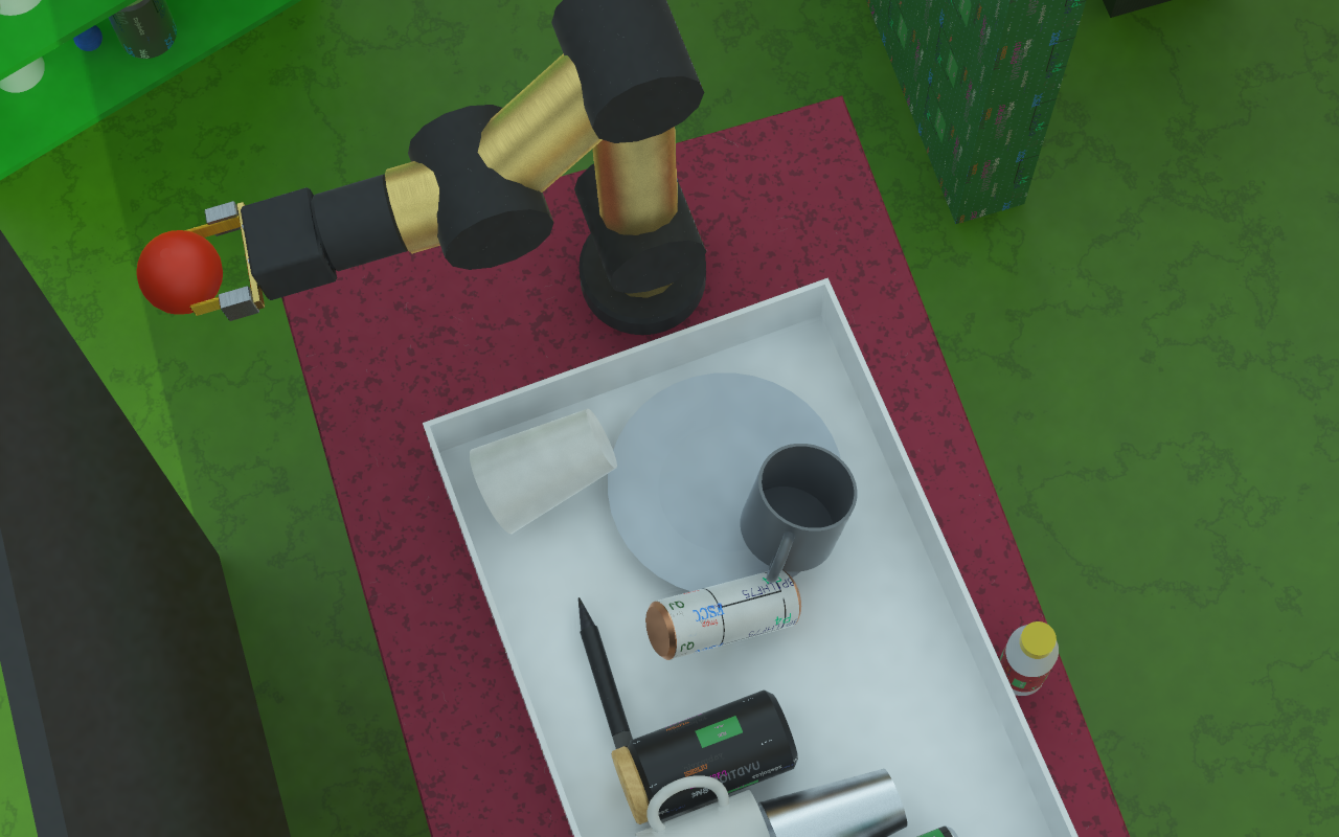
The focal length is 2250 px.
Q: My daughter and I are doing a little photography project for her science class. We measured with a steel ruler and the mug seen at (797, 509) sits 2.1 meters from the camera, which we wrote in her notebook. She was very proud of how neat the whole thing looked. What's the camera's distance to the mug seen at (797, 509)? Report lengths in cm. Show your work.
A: Depth = 210.0 cm (as stated)
So the depth is 210.0 cm.
